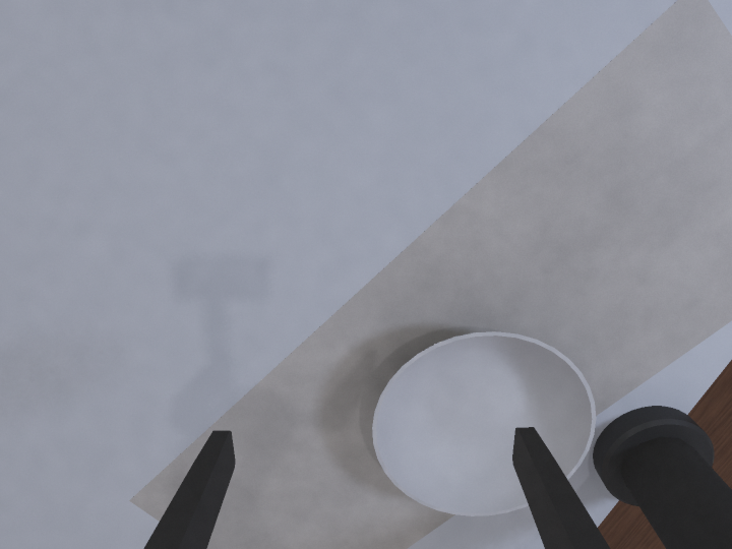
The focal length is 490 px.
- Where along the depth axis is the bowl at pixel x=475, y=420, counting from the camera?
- 40.3 centimeters
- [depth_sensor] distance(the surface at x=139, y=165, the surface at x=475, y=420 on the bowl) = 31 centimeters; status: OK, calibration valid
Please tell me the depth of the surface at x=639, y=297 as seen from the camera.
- 35.5 centimeters
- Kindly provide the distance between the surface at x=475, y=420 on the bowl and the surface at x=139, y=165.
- 31 centimeters
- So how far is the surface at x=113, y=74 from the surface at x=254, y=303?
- 17.4 centimeters
